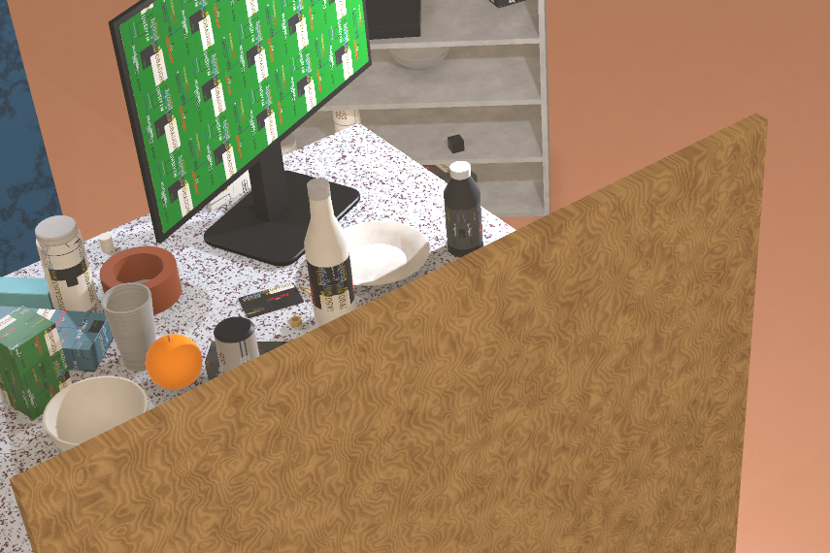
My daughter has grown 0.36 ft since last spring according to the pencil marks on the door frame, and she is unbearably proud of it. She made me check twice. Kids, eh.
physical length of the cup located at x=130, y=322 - 0.3 ft
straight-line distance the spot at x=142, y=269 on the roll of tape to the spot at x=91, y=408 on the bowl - 1 ft
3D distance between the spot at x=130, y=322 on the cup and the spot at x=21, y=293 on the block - 0.9 ft
